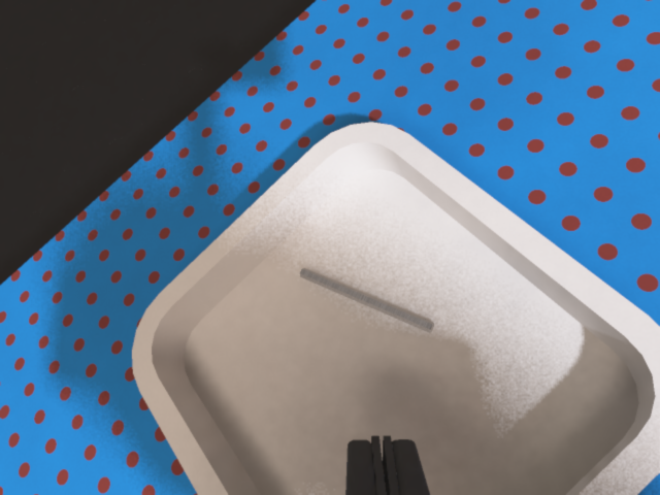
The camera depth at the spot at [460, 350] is 15.6 cm.
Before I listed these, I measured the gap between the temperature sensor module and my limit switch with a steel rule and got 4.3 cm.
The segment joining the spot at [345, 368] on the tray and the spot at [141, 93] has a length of 160 cm.
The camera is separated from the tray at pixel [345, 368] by 16.6 cm.
